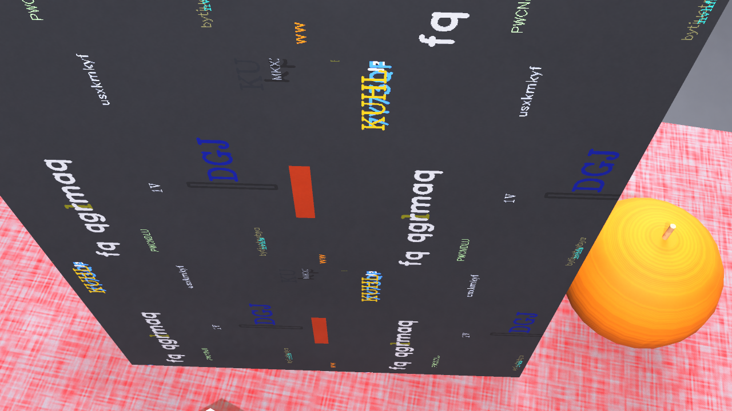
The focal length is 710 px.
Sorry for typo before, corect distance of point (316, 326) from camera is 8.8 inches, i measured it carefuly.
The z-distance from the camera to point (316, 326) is 8.8 inches.
